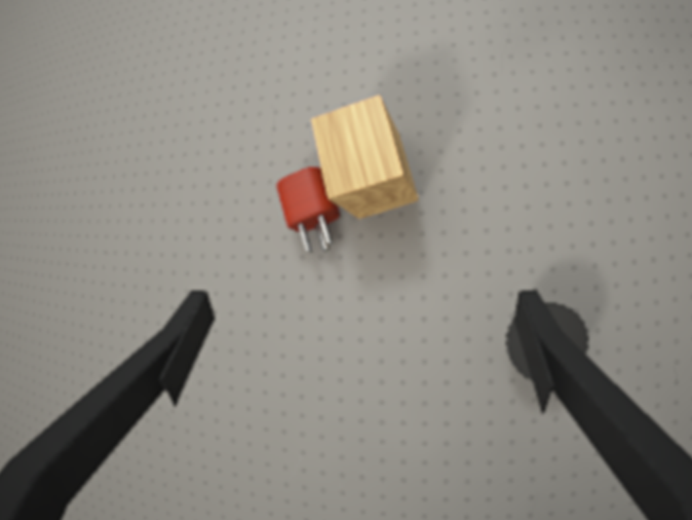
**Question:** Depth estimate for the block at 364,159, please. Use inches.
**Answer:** 8.2 in

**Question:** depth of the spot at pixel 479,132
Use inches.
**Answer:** 9.7 in

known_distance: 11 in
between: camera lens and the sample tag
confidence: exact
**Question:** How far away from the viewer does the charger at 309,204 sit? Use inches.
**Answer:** 9.6 in

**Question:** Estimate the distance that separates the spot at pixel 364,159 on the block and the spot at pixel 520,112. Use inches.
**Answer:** 4.2 in

